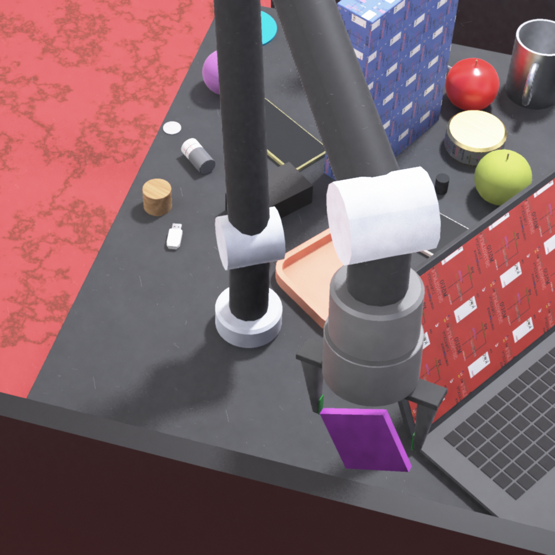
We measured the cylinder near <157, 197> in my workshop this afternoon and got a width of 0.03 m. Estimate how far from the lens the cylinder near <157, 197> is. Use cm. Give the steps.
Actual span = 3.0 cm (as stated)
Edges: (143, 198), (171, 196)
Span in the image = √((171 − 143)² + (198 − 196)²) = 28 px
Focal length ≈ 1320 px
Depth = focal length × actual span / span in the image = 1320 × 3.0 / 28 = 141.4 cm
